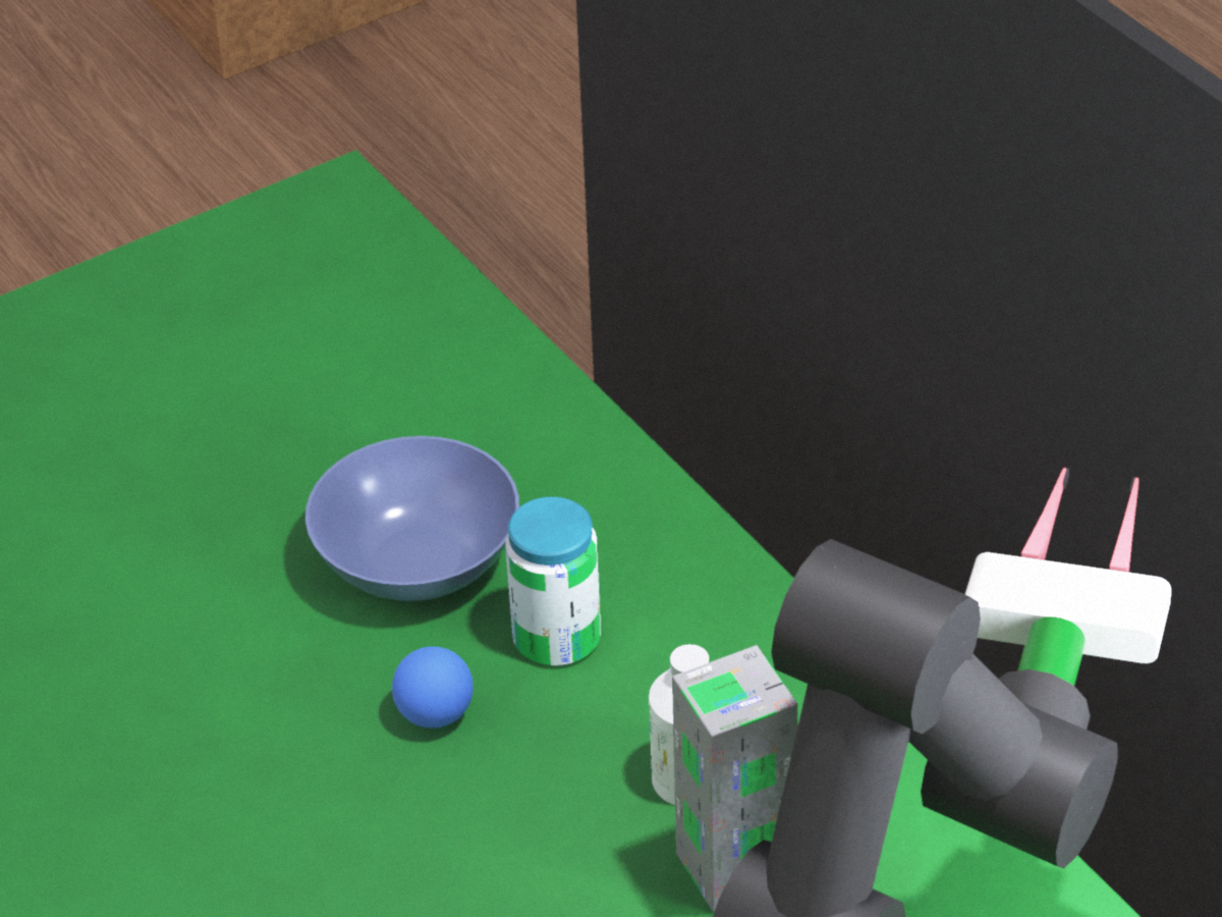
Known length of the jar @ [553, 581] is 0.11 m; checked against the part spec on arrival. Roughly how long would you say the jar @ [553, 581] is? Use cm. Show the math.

Real size = 11.0 cm (your figure)
No estimate is needed, so the answer is 11.0 cm.
